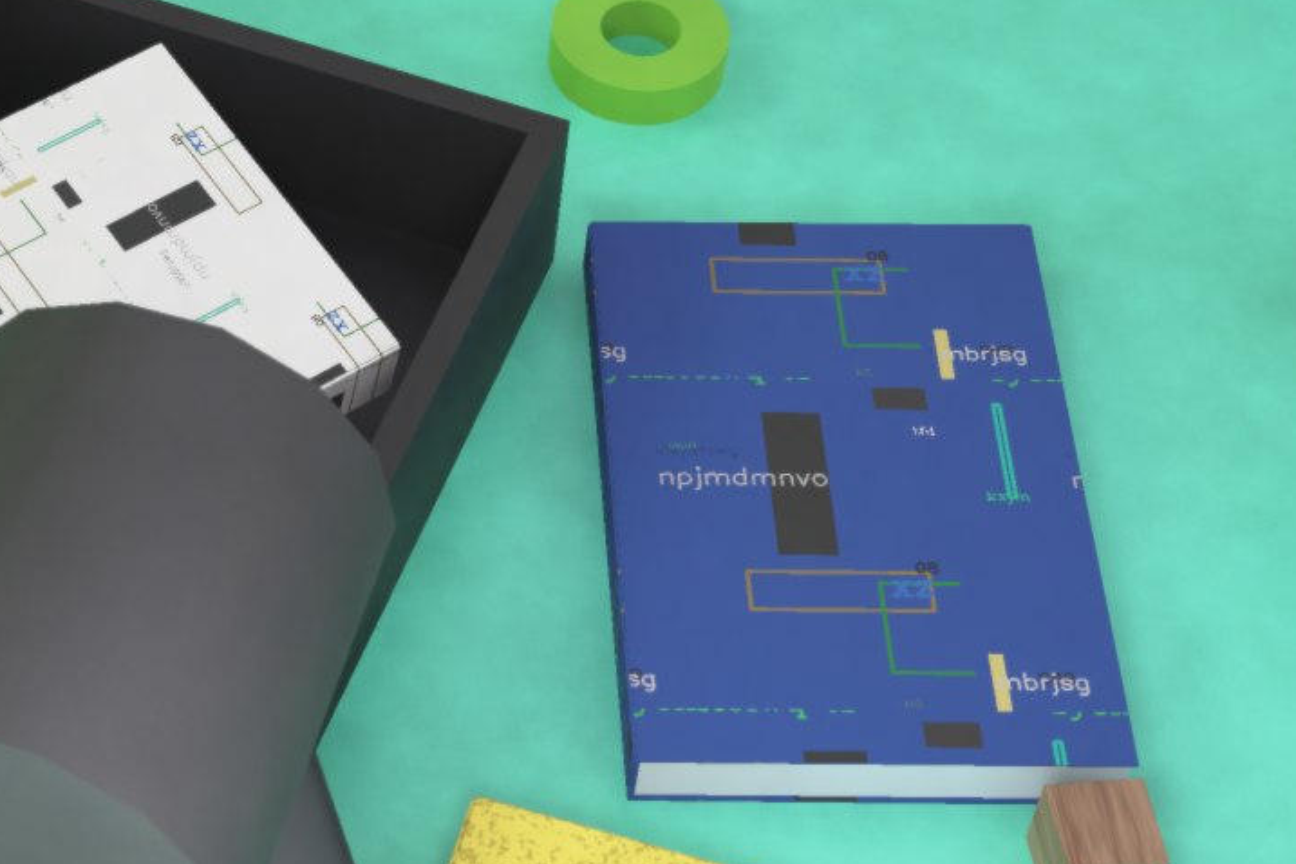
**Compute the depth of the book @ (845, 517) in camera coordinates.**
114.7 cm

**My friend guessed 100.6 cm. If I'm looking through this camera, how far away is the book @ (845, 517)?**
114.7 cm

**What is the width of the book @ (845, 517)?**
16.9 cm

